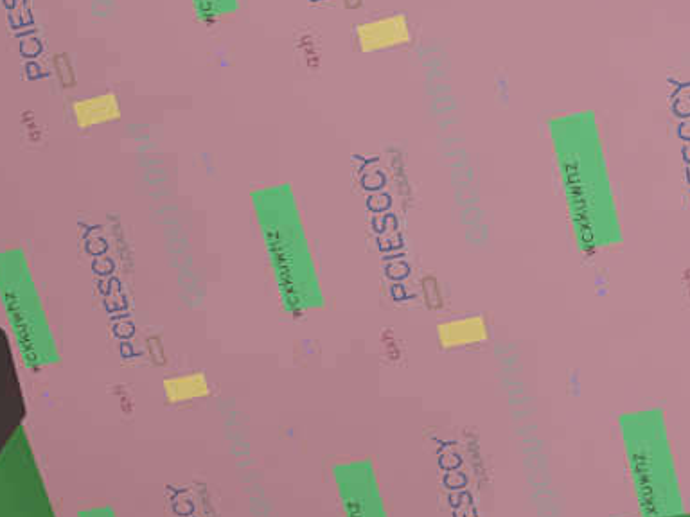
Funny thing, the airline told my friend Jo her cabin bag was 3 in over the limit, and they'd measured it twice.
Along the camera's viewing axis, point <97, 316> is 8.5 in out.
